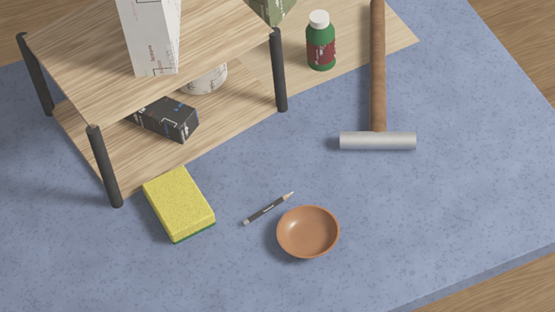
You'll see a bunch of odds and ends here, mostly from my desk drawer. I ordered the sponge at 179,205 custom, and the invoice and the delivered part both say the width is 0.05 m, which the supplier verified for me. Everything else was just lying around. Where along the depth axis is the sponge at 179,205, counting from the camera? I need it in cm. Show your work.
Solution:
Physical size = 5.0 cm (given)
Endpoints: (157, 217), (199, 192)
Size in the image = sqrt((199 - 157)^2 + (217 - 192)^2) = 49 px
Focal length ≈ 960 px
Depth = focal length * physical size / size in the image = 960 * 5.0 / 49 = 98.0 cm
